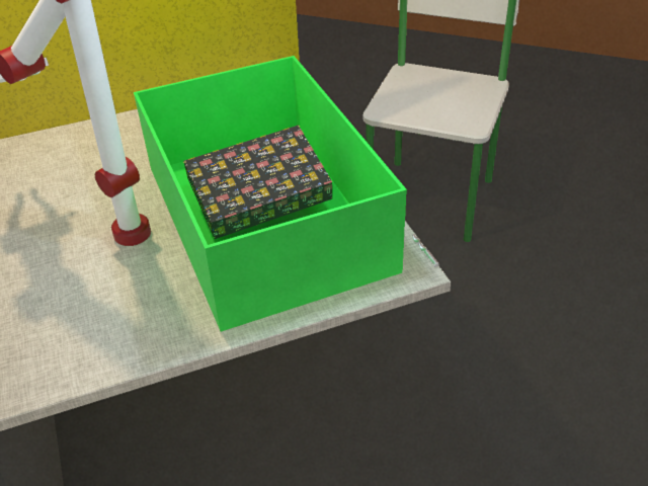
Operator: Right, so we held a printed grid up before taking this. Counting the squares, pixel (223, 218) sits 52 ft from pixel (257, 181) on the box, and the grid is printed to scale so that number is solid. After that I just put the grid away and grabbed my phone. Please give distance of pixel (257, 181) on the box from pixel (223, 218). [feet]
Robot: About 0.4 ft, going by the photo. Is 52 ft a typo?
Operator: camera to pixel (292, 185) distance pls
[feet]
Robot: around 5.4 ft
